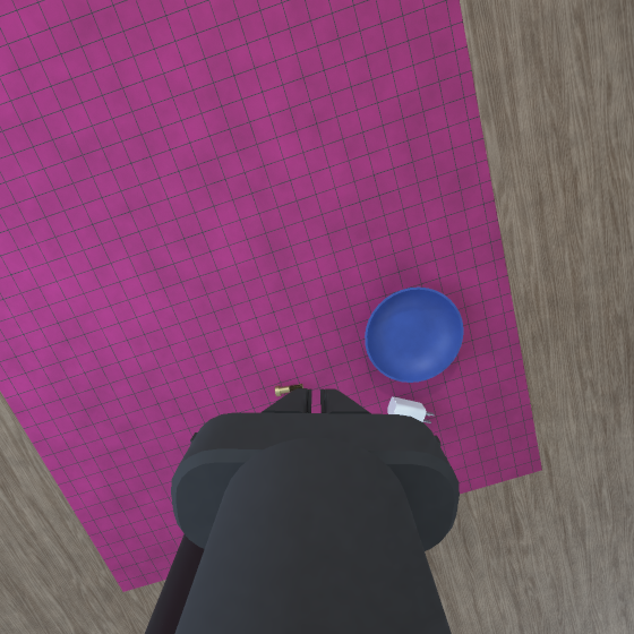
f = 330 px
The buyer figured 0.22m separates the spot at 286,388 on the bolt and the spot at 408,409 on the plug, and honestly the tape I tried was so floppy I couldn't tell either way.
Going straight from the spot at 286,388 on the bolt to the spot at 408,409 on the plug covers 0.174m.
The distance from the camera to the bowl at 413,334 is 0.467m.
